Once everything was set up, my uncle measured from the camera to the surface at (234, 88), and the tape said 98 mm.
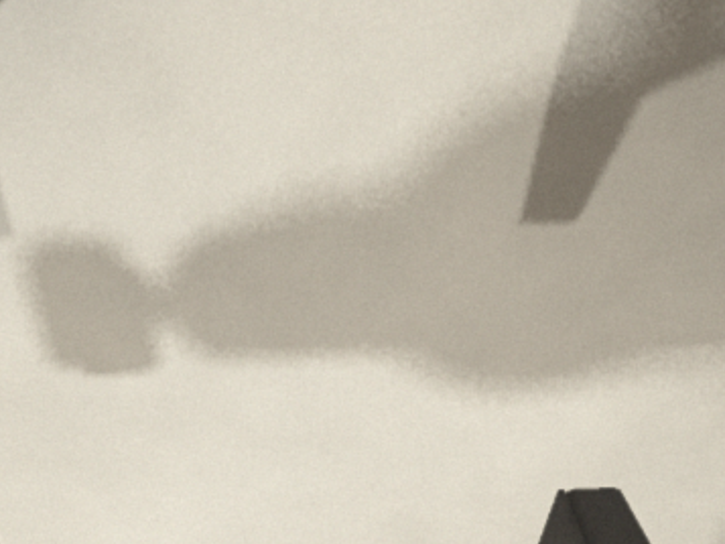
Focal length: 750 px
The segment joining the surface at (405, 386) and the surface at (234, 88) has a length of 61 mm.
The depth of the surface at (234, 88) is 98 mm.
